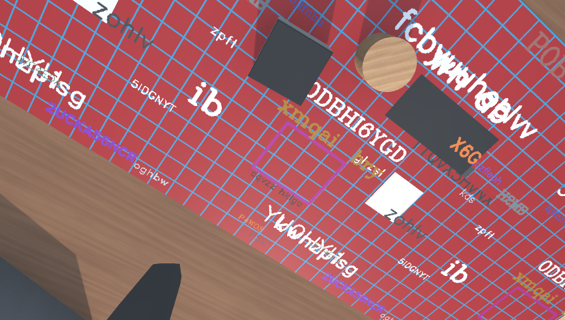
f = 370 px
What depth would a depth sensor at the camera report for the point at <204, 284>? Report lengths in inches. Estimated at 10.7 inches.
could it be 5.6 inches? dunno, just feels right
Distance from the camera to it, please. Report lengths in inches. Around 10.7 inches.
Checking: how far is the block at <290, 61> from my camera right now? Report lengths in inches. Approximately 6.9 inches.
